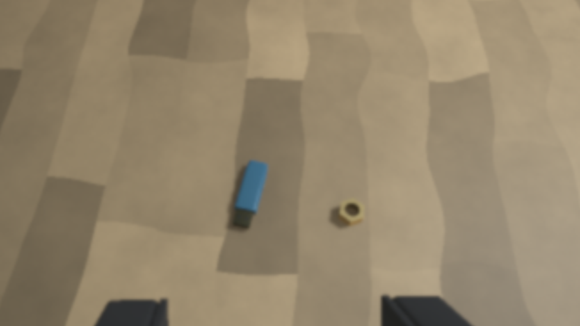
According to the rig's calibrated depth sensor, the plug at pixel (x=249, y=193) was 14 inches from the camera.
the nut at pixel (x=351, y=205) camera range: 14.2 inches.
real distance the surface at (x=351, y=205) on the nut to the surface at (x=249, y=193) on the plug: 2.8 inches.
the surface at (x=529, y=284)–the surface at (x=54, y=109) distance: 14.3 inches.
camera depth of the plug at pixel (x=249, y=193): 14 inches.
